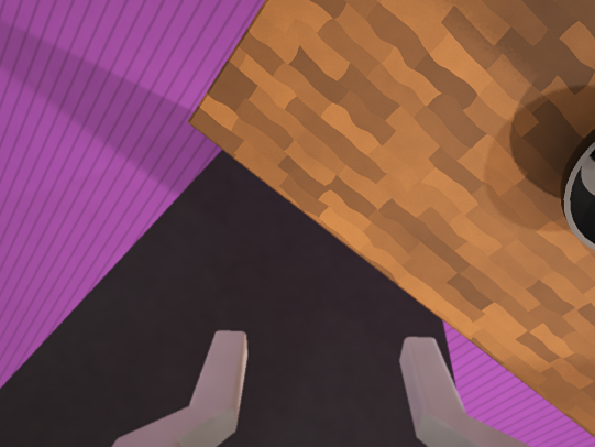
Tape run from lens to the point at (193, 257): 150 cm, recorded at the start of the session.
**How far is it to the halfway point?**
75 cm

